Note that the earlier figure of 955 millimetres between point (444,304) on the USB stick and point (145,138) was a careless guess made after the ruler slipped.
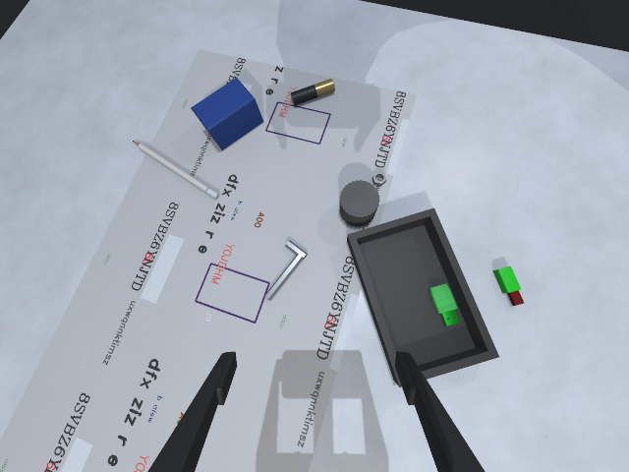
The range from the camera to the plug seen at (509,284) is 258 millimetres.
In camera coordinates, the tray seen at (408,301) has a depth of 268 millimetres.
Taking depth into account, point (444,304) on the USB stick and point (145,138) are 375 millimetres apart.
